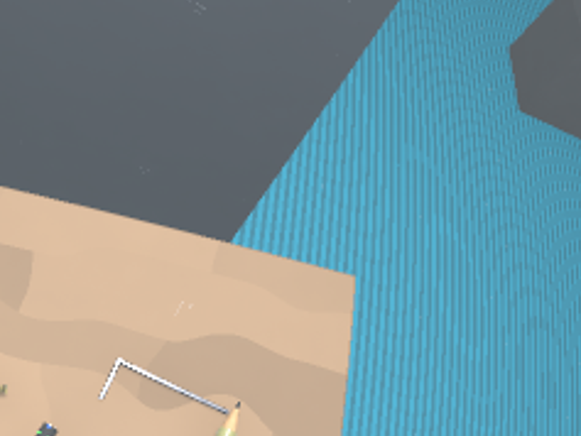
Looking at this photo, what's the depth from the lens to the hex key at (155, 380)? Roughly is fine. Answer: Maybe 0.4 meters.
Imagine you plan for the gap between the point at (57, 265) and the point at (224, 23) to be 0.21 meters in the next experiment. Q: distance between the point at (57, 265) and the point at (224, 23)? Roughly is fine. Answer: Around 0.32 meters.
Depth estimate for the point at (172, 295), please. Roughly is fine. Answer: Estimated at 0.43 meters.
